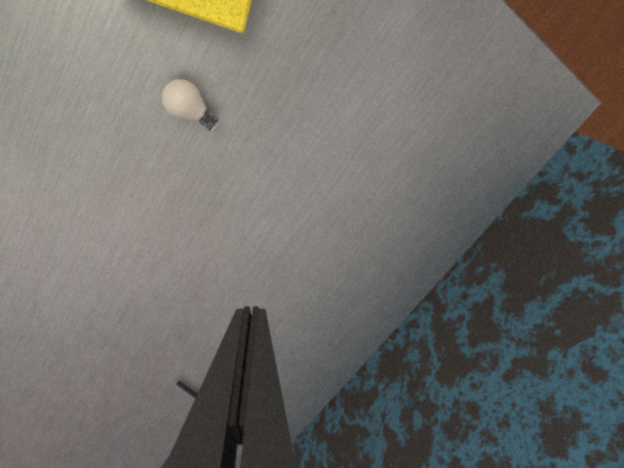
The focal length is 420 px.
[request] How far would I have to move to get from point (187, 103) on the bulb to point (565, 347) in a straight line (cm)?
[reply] 51.5 cm.
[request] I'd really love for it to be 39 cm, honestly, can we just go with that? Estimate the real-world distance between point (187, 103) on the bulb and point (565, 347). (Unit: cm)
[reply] 51.5 cm.
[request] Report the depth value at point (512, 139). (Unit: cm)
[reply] 41.7 cm.
